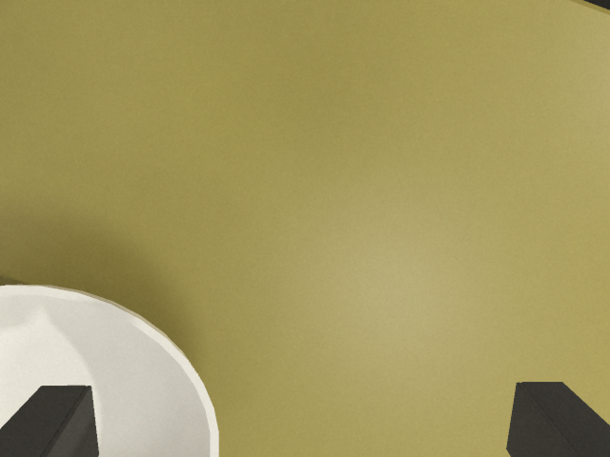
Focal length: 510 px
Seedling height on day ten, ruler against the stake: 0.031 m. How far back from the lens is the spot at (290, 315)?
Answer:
Approx. 0.204 m
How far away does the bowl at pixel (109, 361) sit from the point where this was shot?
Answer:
Approx. 0.201 m
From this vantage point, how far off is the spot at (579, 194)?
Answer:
Approx. 0.197 m
